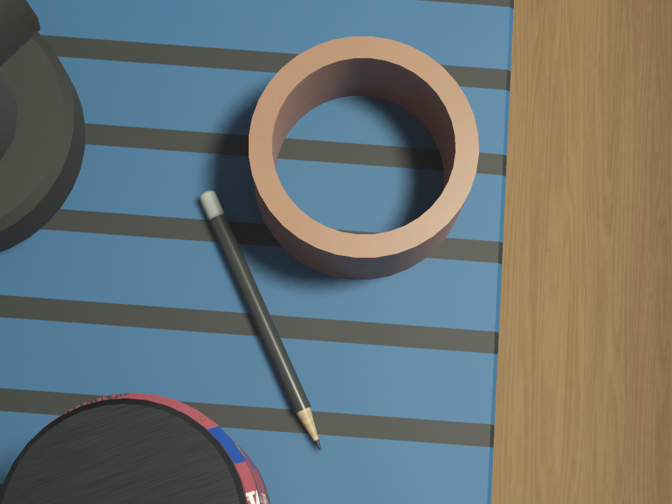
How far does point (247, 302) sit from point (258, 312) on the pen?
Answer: Looks like 0.7 centimetres.
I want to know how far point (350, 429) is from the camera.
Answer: 54.4 centimetres or so.
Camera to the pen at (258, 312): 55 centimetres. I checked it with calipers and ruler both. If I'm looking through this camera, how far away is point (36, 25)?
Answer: The depth is 44.8 centimetres.
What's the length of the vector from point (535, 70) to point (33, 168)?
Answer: I get 79 centimetres.
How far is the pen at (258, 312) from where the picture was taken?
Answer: Based on your figure, 55 centimetres.
